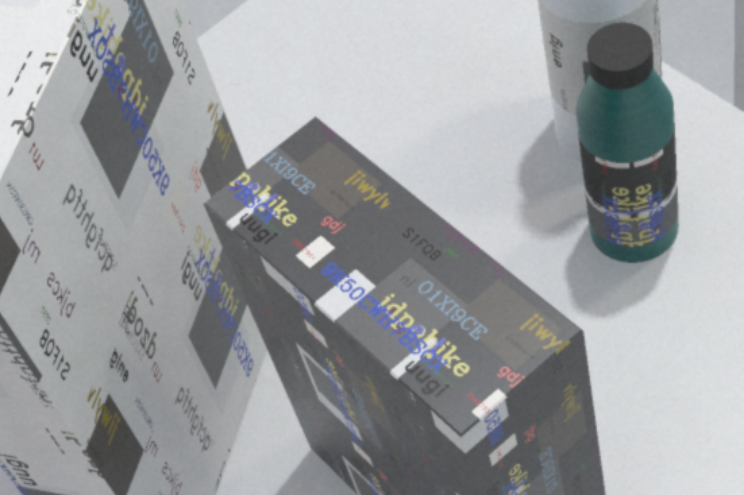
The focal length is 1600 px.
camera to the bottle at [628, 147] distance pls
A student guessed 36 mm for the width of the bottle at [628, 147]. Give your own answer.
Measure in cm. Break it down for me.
True size ≈ 4.5 cm
Edge pixels: (579, 146), (673, 139)
Size in pixels = √((673 - 579)² + (146 - 139)²) = 94 px
Depth = focal length × true size / size in pixels = 1600 × 4.5 / 94 = 76.6 cm
